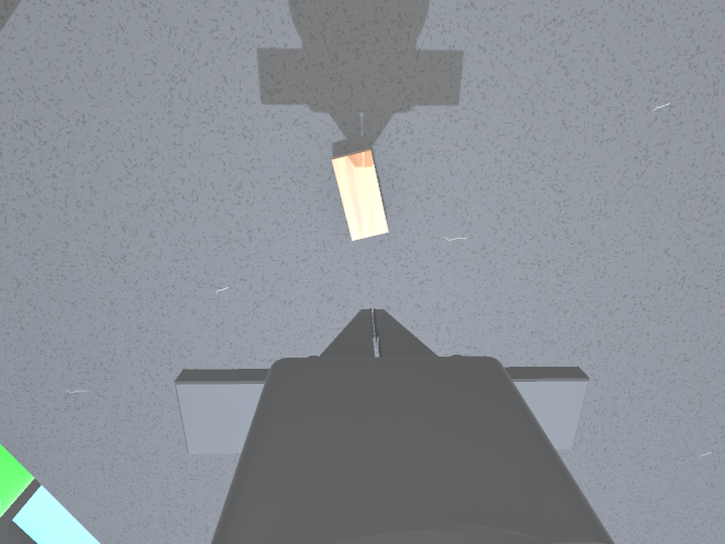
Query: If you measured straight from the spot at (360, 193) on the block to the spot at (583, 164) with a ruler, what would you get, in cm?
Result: about 13 centimeters
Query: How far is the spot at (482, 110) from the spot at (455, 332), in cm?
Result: about 14 centimeters
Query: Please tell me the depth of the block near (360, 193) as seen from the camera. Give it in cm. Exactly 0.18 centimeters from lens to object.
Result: That 0.18 centimeters doesn't fit this picture. I'd estimate 22 centimeters.
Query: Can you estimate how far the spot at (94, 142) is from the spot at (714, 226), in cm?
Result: about 37 centimeters
